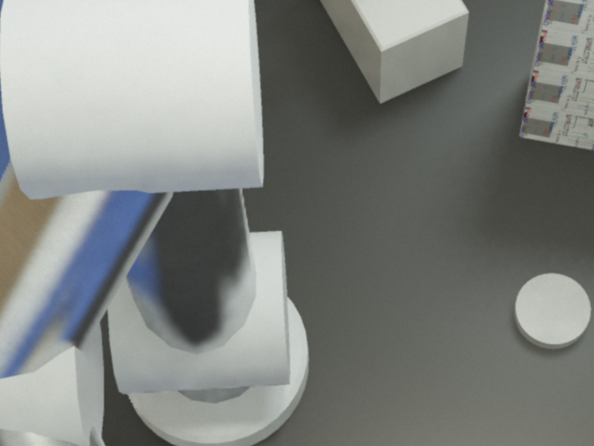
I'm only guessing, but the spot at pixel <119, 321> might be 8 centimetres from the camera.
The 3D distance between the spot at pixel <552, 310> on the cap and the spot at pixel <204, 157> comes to 50 centimetres.
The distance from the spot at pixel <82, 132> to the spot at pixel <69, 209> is 6 centimetres.
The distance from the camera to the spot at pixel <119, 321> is 101 centimetres.
